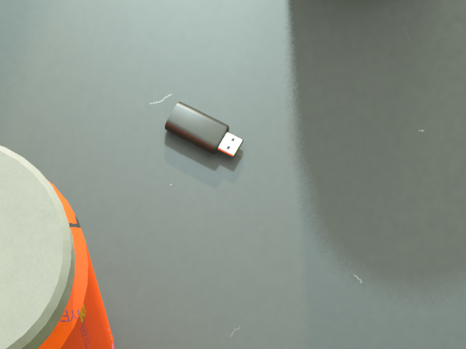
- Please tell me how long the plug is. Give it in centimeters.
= 2.8
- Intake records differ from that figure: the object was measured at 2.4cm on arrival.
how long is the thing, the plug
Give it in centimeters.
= 2.4
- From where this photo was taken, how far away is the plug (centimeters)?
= 45.7
